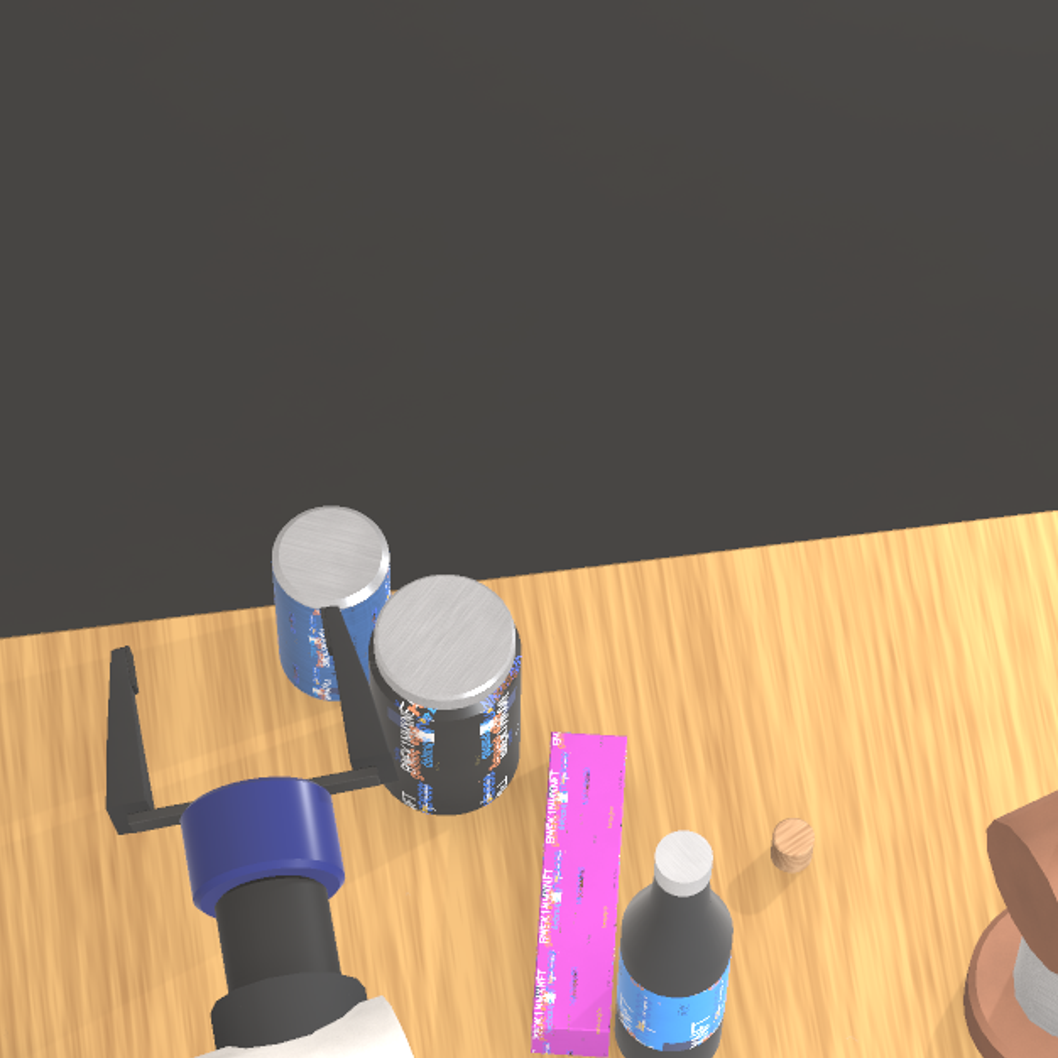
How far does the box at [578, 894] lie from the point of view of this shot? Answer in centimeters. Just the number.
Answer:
269
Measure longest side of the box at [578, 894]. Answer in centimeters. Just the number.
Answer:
19
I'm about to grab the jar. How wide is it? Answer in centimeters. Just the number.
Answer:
8
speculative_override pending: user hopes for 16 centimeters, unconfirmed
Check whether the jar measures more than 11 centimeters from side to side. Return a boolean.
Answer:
False
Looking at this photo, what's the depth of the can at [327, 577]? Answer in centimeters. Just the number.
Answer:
268
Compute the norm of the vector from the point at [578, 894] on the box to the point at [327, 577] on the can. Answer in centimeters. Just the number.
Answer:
23
